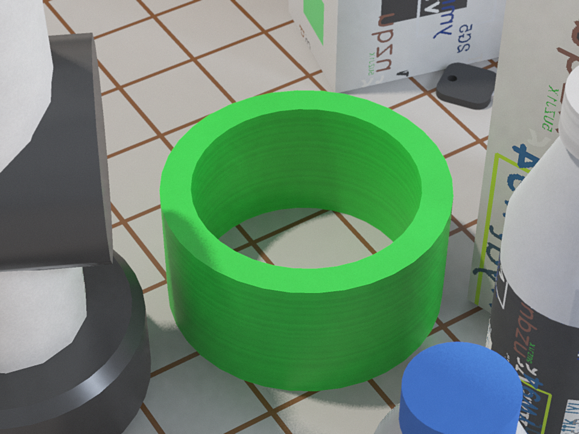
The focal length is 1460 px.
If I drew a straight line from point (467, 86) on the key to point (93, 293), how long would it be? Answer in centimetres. 19.6 cm
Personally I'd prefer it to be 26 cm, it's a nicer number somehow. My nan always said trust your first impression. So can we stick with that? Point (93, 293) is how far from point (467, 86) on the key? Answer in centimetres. 19.6 cm
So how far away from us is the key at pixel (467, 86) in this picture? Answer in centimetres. 58.6 cm
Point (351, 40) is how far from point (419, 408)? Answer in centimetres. 24.2 cm
